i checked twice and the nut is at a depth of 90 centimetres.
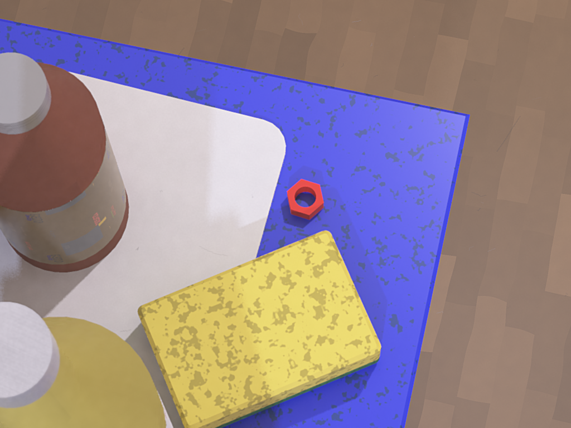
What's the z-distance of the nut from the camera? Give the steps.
Depth ≈ 90.0 cm (from the question)
No estimate is needed, so the answer is 90.0 cm.
